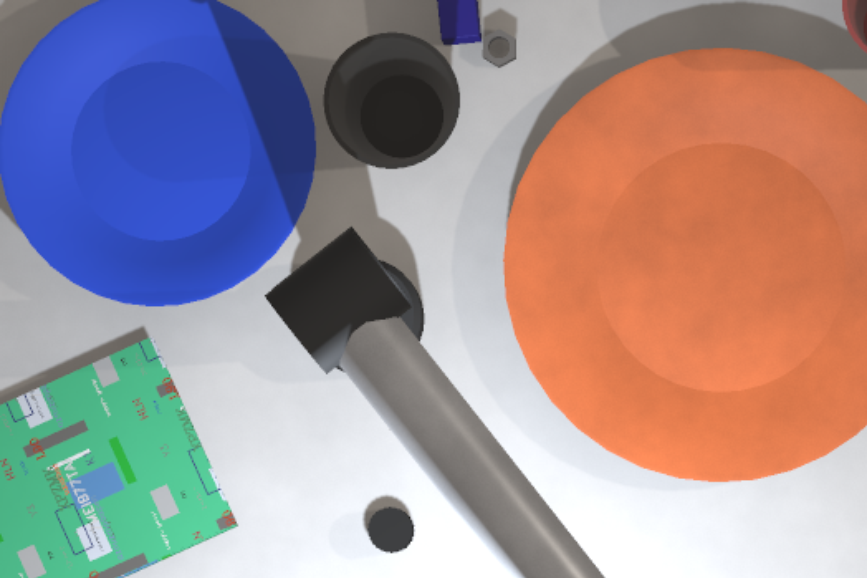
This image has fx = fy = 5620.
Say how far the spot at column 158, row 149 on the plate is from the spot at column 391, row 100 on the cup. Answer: 14 cm
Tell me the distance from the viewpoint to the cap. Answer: 331 cm
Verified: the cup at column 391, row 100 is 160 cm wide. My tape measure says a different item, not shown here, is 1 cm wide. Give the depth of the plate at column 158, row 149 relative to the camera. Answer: 333 cm
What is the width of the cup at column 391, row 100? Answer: 160 cm can't be right. It looks like about 8 cm.
